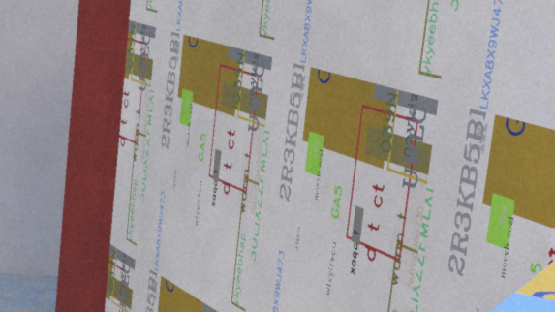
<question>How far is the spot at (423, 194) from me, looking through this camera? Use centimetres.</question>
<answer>around 28.5 centimetres</answer>
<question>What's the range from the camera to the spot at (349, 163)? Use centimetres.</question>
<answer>around 31.1 centimetres</answer>
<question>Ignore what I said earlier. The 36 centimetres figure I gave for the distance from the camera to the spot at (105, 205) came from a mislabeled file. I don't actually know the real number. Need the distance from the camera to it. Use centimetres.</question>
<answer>around 272.6 centimetres</answer>
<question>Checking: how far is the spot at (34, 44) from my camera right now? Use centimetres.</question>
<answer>around 358.8 centimetres</answer>
